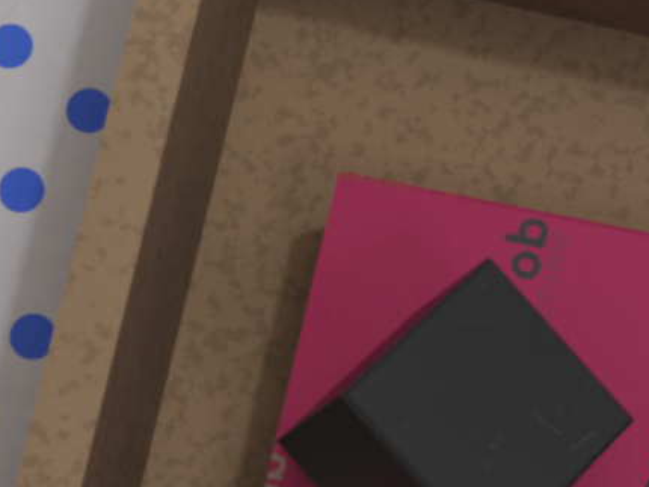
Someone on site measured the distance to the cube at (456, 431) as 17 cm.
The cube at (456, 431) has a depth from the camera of 17 cm.
